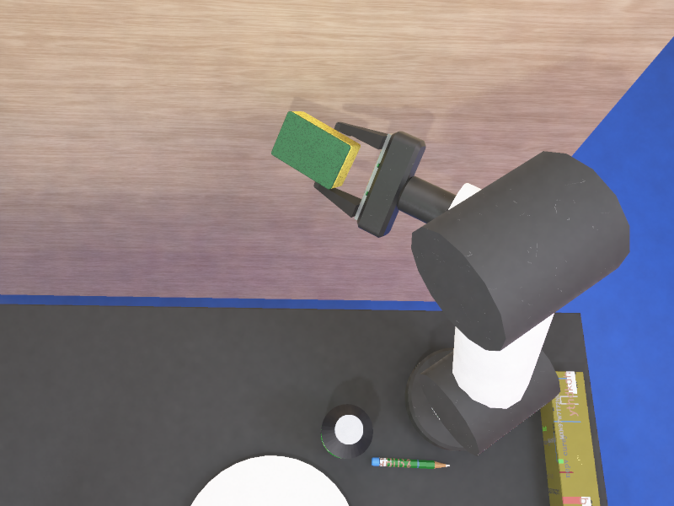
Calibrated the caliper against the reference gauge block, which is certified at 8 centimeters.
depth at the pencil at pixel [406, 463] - 70 centimeters
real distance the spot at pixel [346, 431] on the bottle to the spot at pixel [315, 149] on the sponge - 31 centimeters
